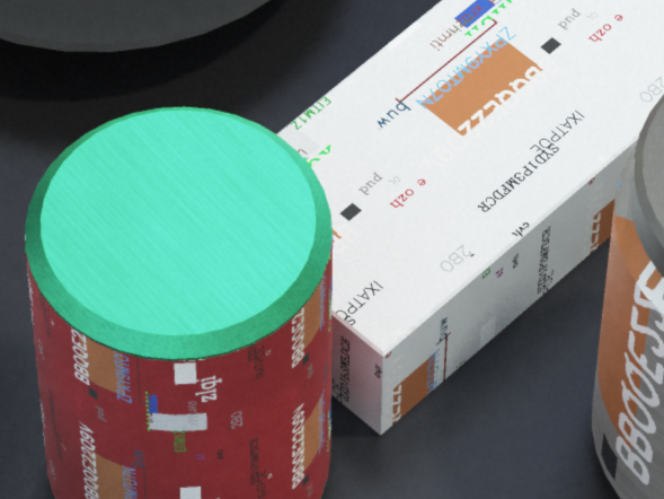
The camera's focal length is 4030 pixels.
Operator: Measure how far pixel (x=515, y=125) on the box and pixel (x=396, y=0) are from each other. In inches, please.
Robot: Roughly 3.5 inches.
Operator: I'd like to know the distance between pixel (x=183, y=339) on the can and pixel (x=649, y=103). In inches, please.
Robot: Roughly 7.3 inches.
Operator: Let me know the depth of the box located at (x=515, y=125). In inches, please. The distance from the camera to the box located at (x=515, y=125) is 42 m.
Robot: I think there's been a mix-up: it looks like 42.2 inches, not 42 m.
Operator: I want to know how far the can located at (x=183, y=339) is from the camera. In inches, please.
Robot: Roughly 37.3 inches.
